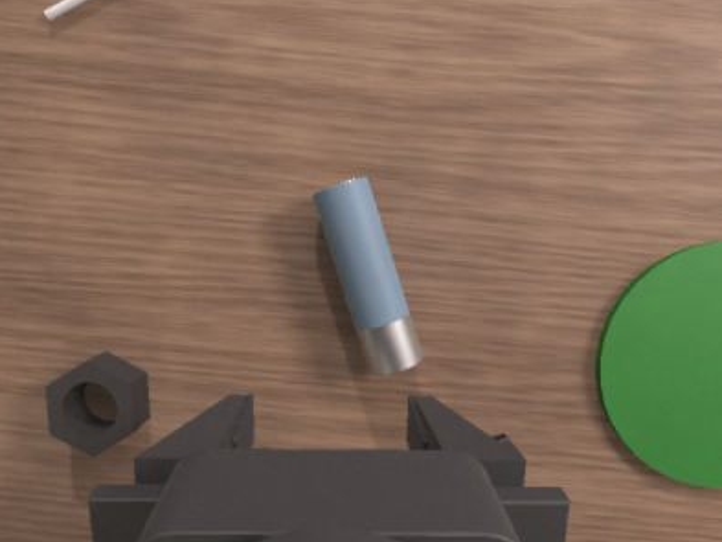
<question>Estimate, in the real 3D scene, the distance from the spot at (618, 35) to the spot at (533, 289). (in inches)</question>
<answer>3.9 inches.</answer>
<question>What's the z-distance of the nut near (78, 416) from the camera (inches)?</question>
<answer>8 inches.</answer>
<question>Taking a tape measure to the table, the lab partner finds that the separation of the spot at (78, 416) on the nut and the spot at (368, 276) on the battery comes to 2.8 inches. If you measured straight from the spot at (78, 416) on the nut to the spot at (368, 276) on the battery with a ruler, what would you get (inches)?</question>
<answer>2.8 inches.</answer>
